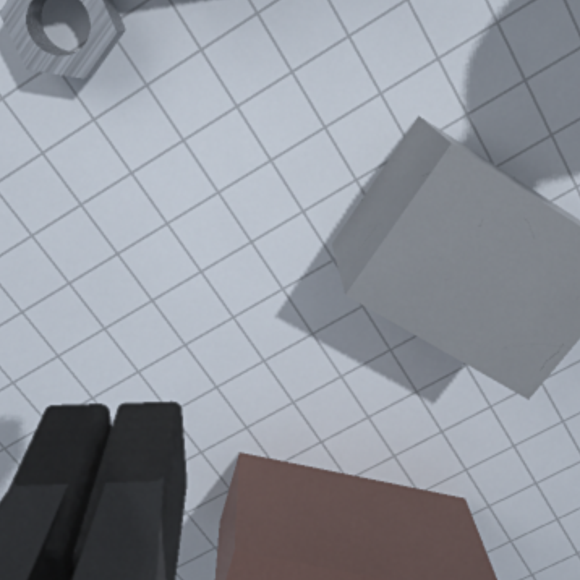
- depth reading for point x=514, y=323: 0.237 m
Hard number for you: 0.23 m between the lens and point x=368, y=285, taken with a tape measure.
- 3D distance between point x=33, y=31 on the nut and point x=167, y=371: 0.137 m
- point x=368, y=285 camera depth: 0.23 m
